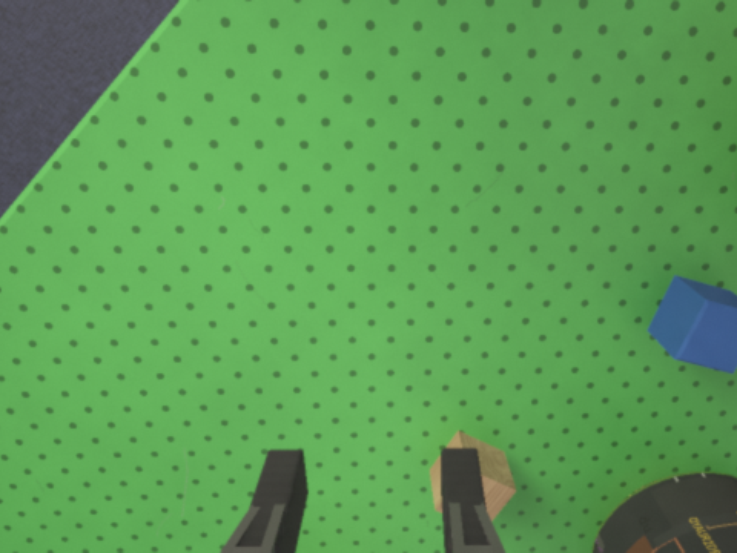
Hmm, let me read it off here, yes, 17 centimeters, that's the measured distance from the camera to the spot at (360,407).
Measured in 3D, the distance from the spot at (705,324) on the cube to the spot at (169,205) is 13.5 centimeters.
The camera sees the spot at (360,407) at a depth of 17 centimeters.
